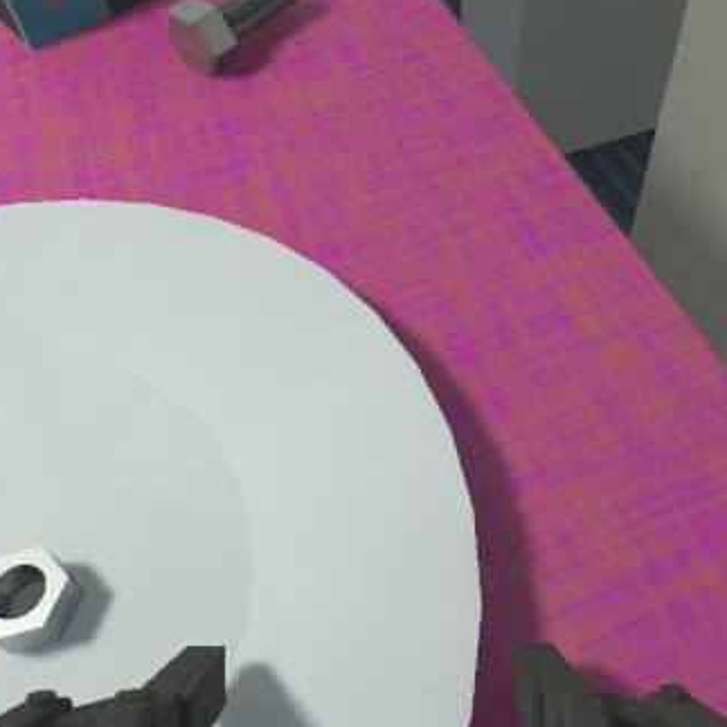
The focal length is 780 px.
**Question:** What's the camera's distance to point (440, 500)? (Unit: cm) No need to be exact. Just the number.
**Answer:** 18

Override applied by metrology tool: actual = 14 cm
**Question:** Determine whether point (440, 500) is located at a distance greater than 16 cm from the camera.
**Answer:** No

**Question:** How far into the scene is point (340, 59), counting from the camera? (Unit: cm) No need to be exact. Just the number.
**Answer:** 25

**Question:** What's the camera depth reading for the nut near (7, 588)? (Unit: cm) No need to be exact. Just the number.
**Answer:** 15

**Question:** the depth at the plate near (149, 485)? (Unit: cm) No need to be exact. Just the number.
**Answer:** 16

